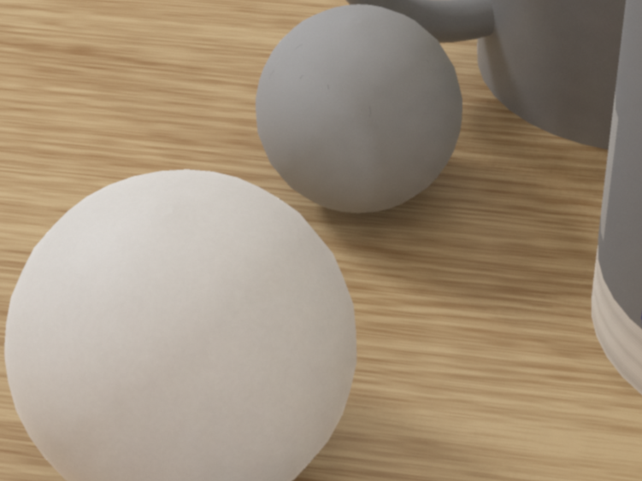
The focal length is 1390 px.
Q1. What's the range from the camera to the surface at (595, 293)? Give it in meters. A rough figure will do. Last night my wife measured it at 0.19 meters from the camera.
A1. 0.19 meters.

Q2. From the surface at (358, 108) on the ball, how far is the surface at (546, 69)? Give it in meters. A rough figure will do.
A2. 0.04 meters.

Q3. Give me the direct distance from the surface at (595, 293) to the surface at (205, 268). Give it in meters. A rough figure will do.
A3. 0.07 meters.

